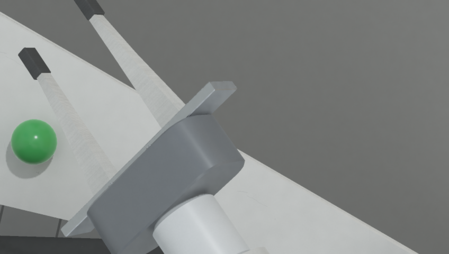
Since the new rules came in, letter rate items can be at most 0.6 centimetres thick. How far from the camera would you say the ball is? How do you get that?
Physical span ~ 3.9 cm
Opposite edges: (10, 142), (56, 142)
Apparent span = 56 - 10 = 46 px
Focal length ~ 1130 px
Distance from the camera = focal length * physical span / apparent span = 1130 * 3.9 / 46 = 95.8 cm
